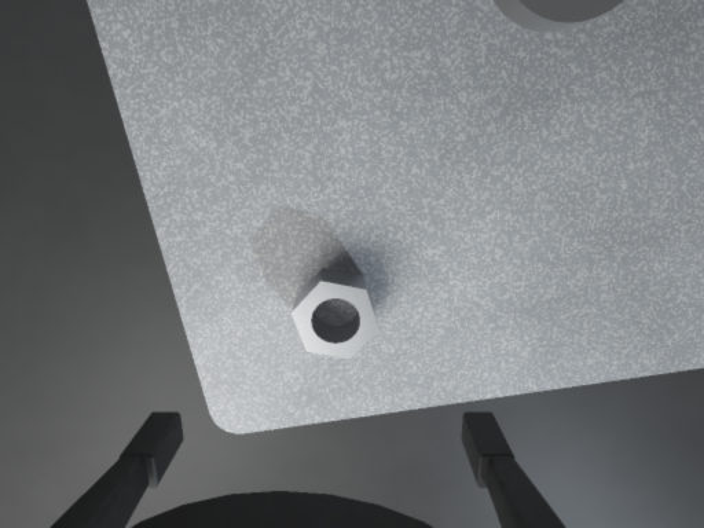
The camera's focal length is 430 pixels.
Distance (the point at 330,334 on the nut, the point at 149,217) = 10.9cm
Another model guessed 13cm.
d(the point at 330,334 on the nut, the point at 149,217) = 10.9cm
